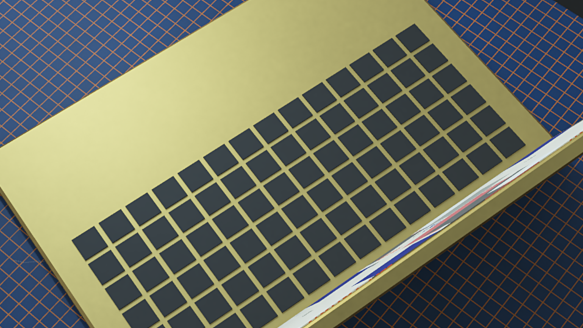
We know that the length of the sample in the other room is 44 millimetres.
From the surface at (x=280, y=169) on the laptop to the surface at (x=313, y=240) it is 52 millimetres.
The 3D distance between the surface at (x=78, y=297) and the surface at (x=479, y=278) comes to 239 millimetres.
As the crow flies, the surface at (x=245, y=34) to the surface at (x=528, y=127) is 193 millimetres.
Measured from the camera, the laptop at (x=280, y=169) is 705 millimetres away.
